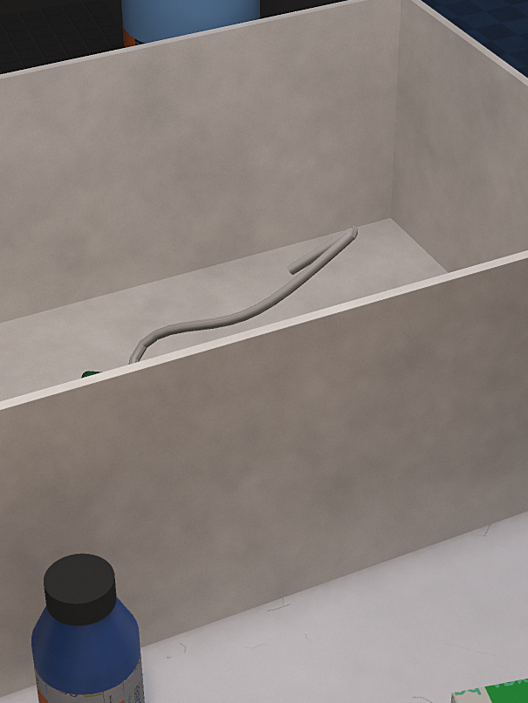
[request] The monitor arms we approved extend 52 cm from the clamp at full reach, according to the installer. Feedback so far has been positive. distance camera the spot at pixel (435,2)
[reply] 315 cm
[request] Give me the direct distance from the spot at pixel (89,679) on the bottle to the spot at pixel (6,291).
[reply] 38 cm
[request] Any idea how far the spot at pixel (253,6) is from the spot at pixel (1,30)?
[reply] 41 cm
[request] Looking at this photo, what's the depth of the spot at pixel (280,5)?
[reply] 117 cm
